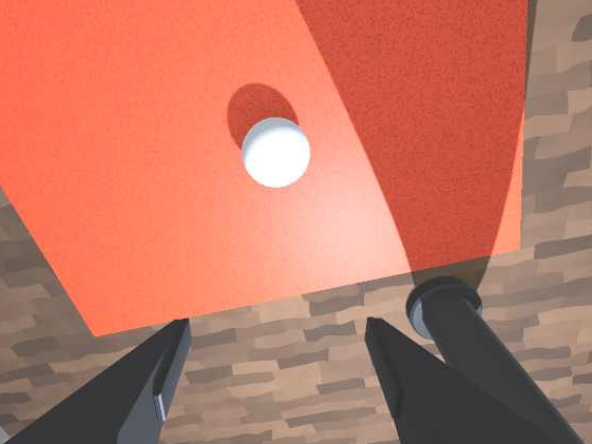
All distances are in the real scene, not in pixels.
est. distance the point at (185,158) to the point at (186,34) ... 12 cm
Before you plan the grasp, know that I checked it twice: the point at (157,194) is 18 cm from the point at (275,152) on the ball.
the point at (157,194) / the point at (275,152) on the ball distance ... 18 cm
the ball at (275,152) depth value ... 32 cm
